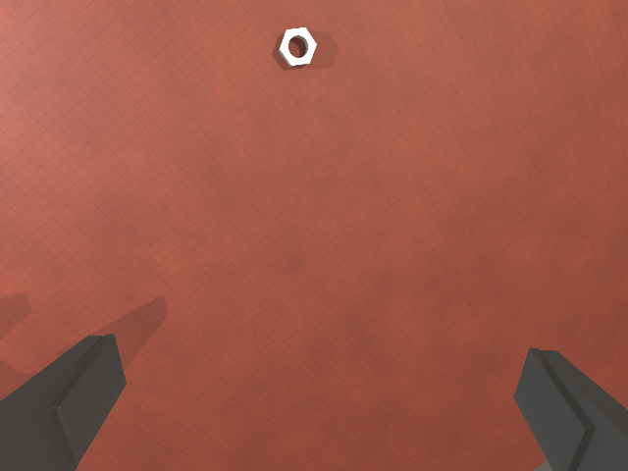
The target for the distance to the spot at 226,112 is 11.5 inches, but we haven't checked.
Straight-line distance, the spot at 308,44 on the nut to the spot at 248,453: 17.3 inches.
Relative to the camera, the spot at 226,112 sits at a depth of 13.1 inches.
